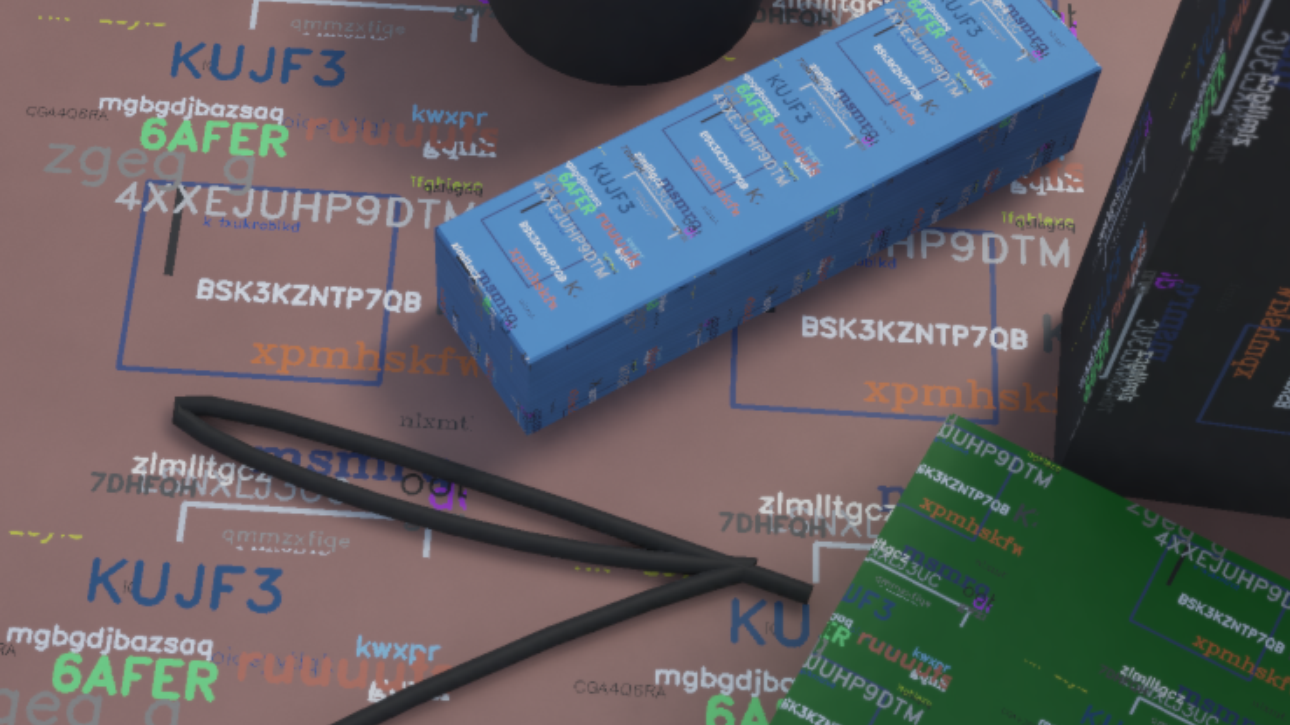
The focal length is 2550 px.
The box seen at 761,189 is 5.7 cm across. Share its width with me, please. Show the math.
Actual size ≈ 5.7 cm (as stated)
No estimate is needed, so the answer is 5.7 cm.
